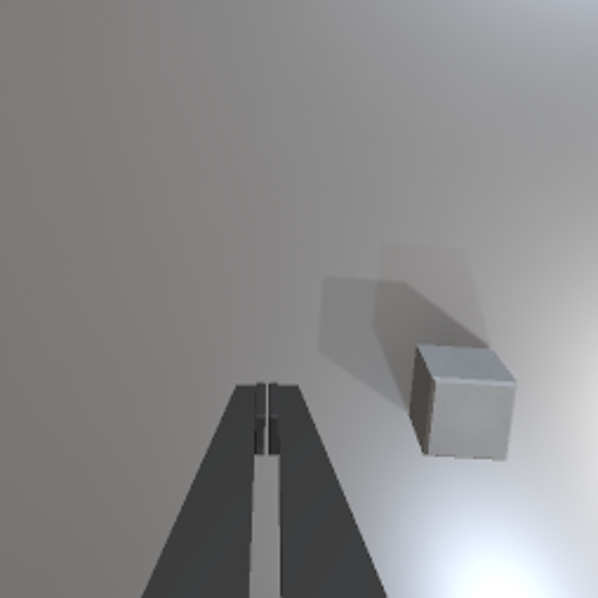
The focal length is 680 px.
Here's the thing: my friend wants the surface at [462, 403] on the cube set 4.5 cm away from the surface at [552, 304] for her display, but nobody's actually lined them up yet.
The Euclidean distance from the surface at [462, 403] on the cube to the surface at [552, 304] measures 6.1 cm.
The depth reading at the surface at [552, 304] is 29.1 cm.
